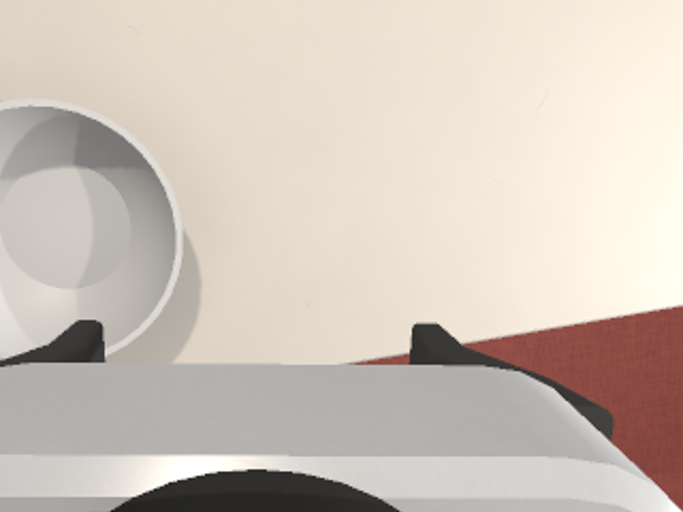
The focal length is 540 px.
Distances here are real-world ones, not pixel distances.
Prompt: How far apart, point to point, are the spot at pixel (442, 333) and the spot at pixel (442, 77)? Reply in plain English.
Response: About 169mm.

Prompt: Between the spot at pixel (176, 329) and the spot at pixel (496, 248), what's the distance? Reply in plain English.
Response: Roughly 174mm in a straight line.

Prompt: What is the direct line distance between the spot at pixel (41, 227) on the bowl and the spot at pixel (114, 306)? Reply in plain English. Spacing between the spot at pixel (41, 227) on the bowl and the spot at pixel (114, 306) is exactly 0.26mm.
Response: Roughly 52mm. The 0.26mm figure must have the wrong number or unit.

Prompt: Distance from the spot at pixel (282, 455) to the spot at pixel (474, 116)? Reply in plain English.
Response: Looks like 248mm.

